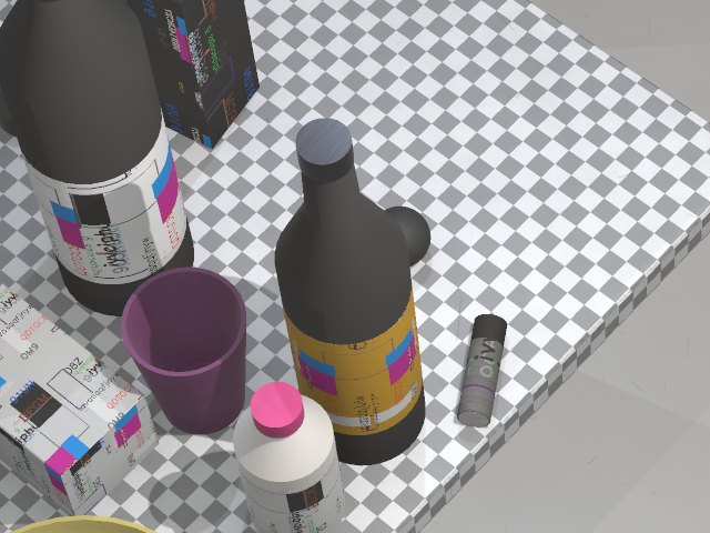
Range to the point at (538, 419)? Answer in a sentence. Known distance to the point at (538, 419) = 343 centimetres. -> The point at (538, 419) is at a depth of 343 centimetres.
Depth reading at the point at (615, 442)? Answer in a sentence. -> The depth of the point at (615, 442) is 340 centimetres.
